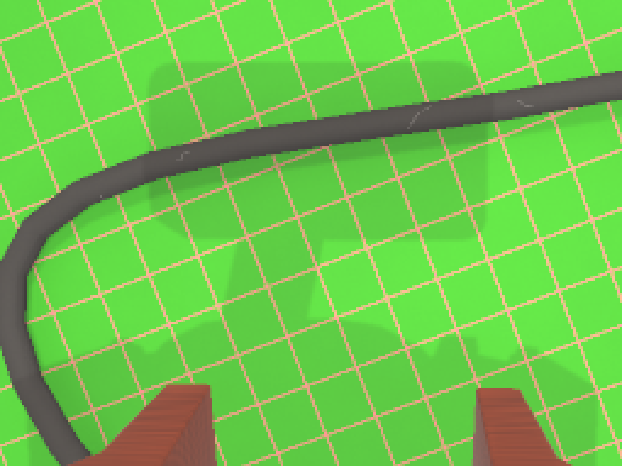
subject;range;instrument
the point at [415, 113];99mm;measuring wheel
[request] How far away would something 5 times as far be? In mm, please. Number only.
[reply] 495
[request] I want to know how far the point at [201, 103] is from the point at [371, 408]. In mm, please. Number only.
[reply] 59
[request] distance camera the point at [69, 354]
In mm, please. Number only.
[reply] 116
